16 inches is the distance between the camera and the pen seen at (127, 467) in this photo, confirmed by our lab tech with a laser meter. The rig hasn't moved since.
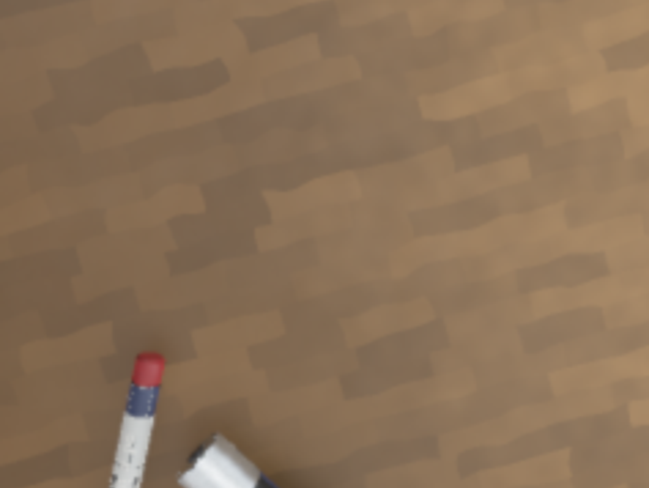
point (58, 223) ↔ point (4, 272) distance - 1.5 inches
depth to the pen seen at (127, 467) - 16 inches
